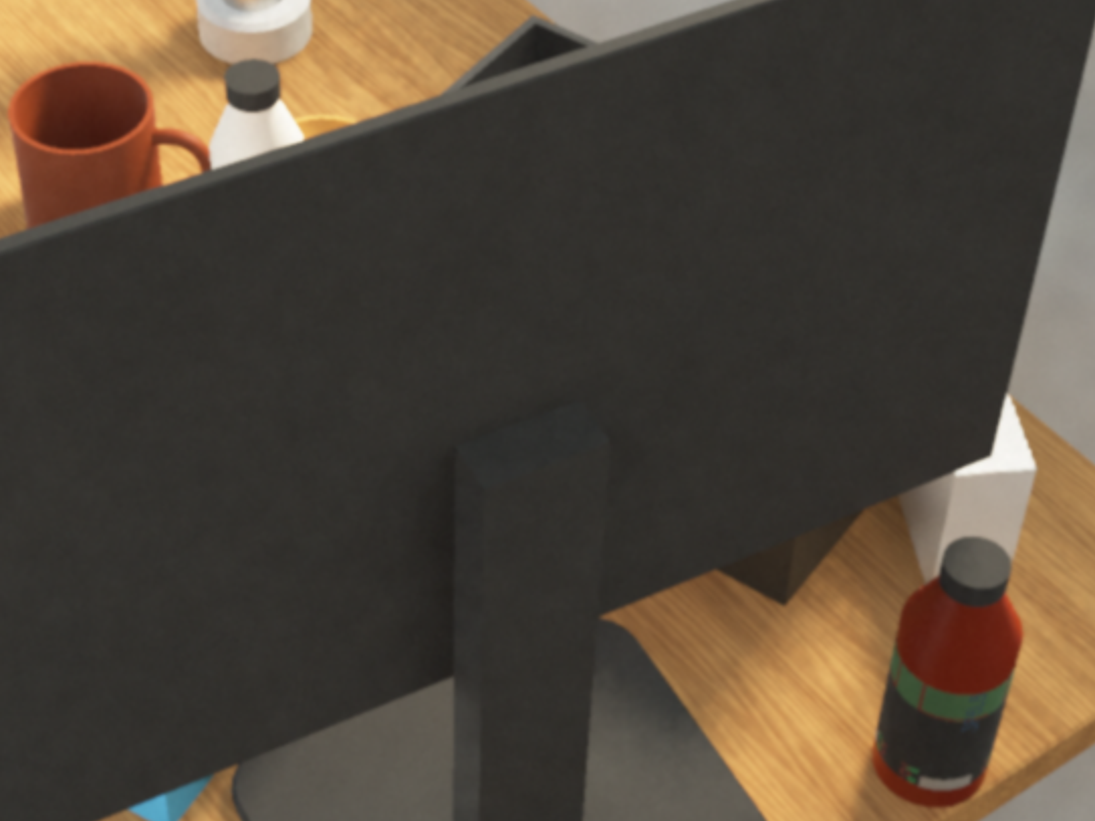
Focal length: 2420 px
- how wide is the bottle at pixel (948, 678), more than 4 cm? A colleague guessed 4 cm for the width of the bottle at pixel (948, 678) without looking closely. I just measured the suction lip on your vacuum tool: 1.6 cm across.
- yes
